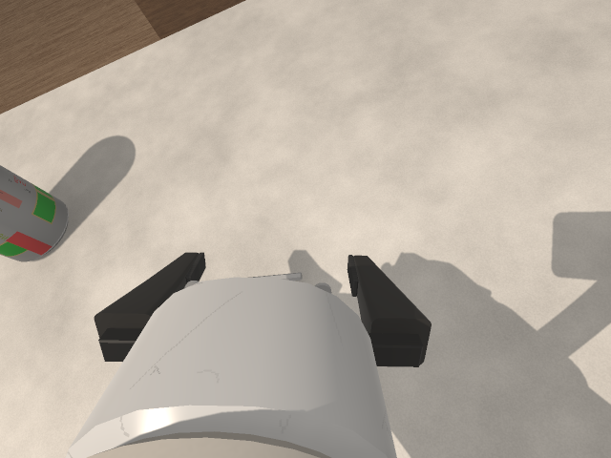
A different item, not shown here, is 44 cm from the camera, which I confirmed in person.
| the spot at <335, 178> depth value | 23 cm. |
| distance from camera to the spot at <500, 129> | 22 cm. |
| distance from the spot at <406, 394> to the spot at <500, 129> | 16 cm. |
